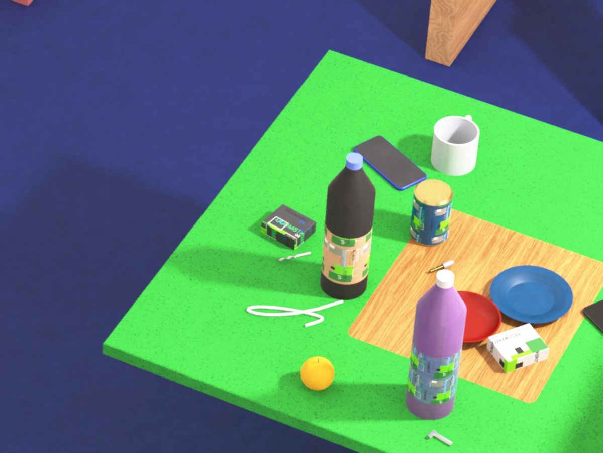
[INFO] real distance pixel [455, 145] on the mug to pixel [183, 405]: 2.8 feet
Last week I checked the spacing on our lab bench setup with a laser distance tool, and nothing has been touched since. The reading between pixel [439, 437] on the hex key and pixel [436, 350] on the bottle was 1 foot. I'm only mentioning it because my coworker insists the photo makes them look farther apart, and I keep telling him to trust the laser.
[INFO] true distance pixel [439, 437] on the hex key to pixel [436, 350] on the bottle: 1 foot
